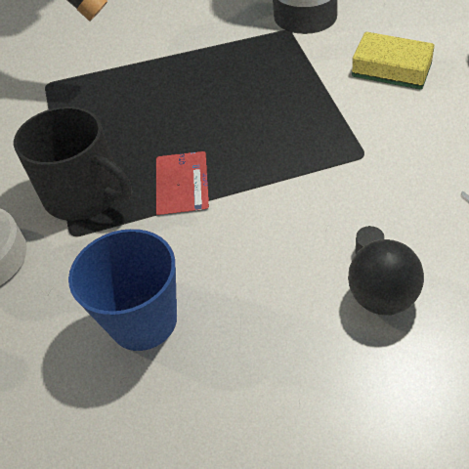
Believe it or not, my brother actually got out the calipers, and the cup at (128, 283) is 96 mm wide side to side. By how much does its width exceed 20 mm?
76 mm
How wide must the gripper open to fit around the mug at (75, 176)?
95 mm
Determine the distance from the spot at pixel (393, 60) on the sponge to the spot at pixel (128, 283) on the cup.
490 mm
